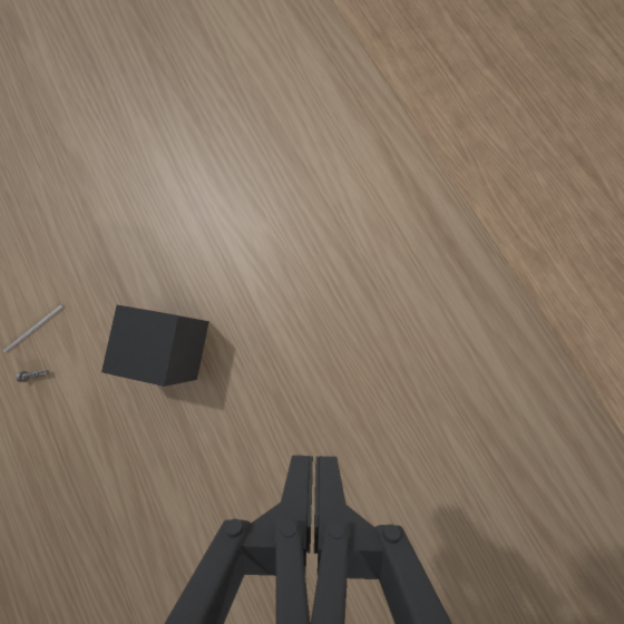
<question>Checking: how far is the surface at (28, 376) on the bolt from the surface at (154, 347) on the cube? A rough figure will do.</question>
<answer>around 0.15 metres</answer>
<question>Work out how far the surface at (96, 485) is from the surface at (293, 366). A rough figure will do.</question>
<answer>around 0.19 metres</answer>
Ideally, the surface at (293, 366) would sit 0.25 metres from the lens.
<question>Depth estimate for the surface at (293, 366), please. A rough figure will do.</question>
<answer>around 0.26 metres</answer>
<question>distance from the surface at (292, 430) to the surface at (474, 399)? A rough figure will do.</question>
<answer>around 0.13 metres</answer>
